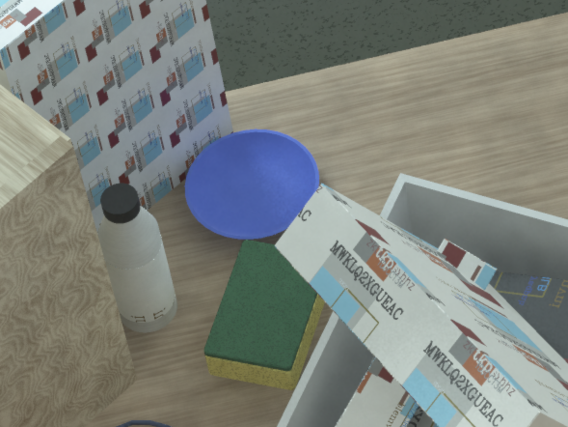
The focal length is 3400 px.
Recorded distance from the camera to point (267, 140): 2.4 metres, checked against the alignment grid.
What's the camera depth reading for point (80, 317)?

2.21 metres

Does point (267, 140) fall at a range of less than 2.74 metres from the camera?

Yes

